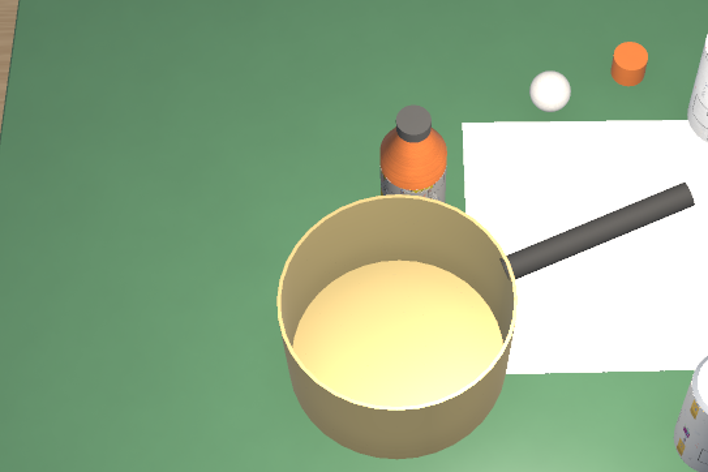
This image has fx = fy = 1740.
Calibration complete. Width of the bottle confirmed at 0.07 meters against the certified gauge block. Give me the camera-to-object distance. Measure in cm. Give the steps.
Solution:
Actual size ≈ 7.0 cm (given)
Opposite edges: (379, 151), (446, 154)
Size in the image = √((446 - 379)² + (154 - 151)²) = 67 px
Distance = focal length · actual size / size in the image = 1740 · 7.0 / 67 = 181.8 cm
